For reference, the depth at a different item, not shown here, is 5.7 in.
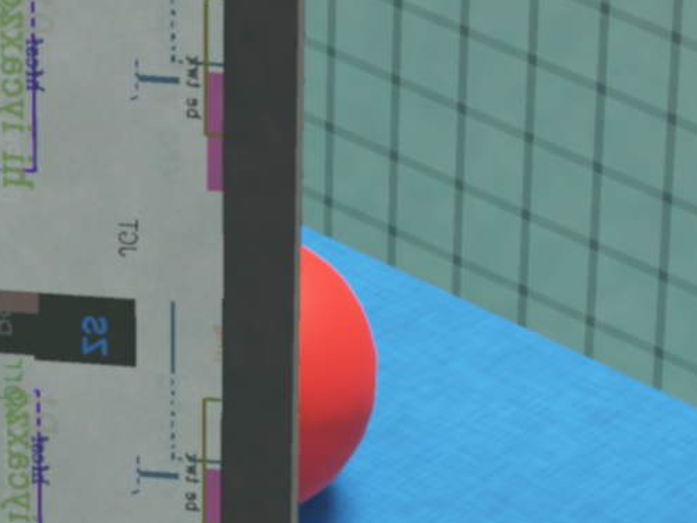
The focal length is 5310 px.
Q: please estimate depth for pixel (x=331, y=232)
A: Around 73 in
